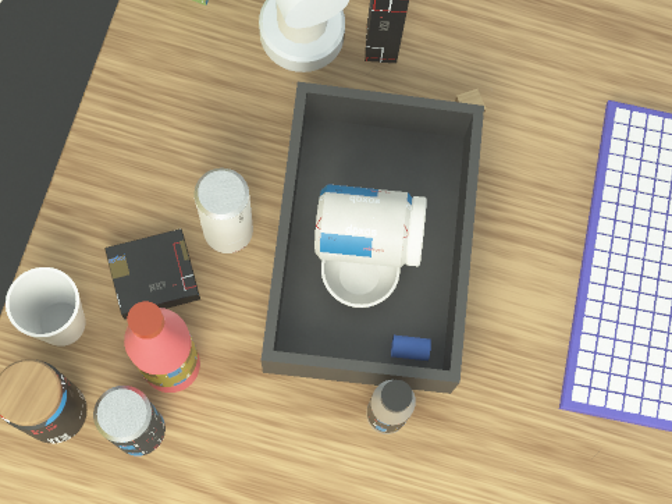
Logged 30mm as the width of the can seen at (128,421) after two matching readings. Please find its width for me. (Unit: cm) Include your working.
Actual span ≈ 3.0 cm, as given
There's nothing to calculate: the width is 3.0 cm.
